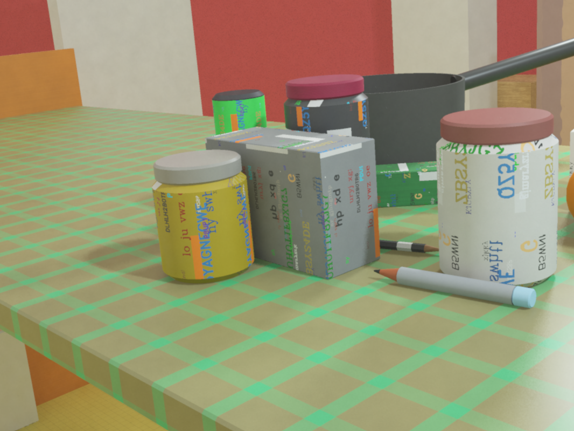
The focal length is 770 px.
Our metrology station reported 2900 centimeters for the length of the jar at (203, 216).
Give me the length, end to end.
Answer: I think there's been a mix-up: it looks like 11.3 centimeters, not 2900 centimeters.
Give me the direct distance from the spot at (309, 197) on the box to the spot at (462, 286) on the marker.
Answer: ~13.9 centimeters
